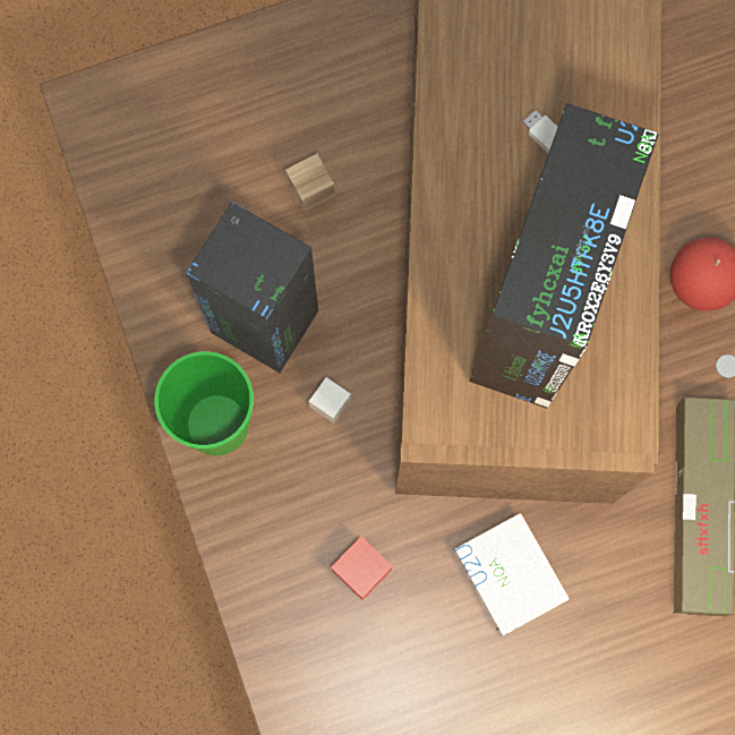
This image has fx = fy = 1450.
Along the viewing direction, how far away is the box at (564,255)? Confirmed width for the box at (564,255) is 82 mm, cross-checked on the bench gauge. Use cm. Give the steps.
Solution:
Real size = 8.2 cm (as stated)
Opposite edges: (518, 241), (611, 274)
Size in pixels = sqrt((611 - 518)**2 + (274 - 241)**2) = 99 px
Depth = focal length * real size / size in pixels = 1450 * 8.2 / 99 = 120.1 cm
